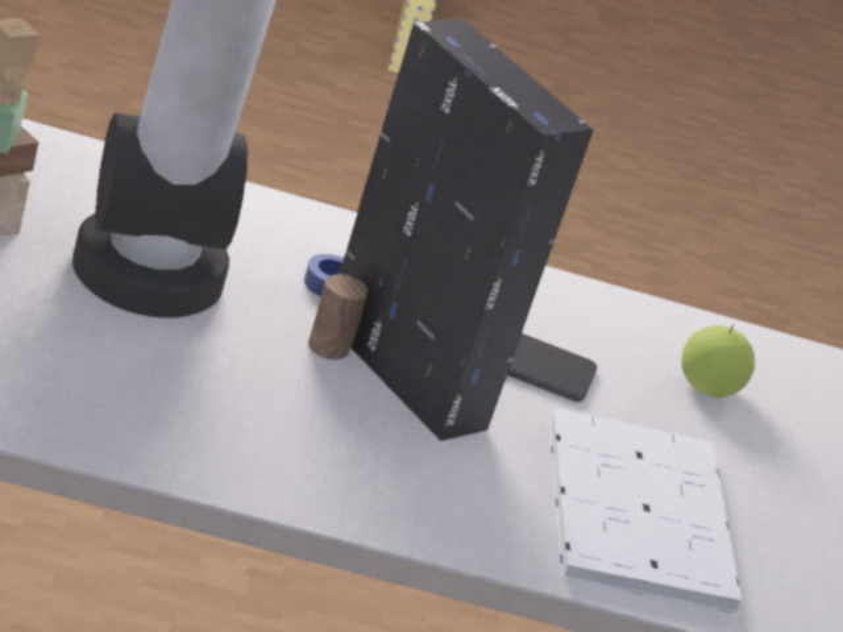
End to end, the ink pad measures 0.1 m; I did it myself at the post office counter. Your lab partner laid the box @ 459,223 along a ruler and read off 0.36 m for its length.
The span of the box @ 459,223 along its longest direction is 0.36 m.
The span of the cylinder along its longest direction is 0.08 m.
